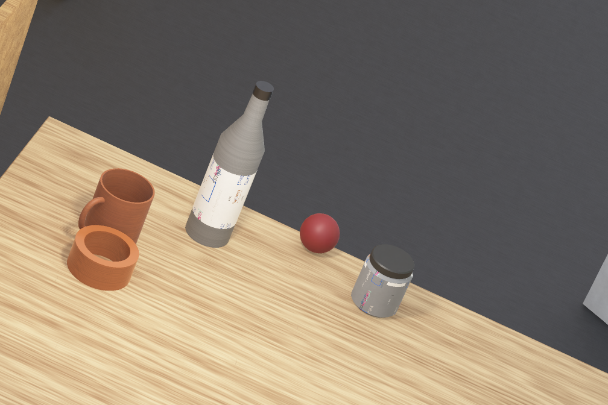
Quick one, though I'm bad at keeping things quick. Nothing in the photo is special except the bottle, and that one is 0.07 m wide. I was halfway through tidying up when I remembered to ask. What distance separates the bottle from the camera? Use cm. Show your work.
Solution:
Physical span ≈ 7.0 cm (your figure)
Edges: (213, 154), (255, 172)
Span in the image = √((255 - 213)² + (172 - 154)²) = 46 px
Focal length ≈ 2670 px
Distance = focal length · physical span / span in the image = 2670 · 7.0 / 46 = 406.3 cm
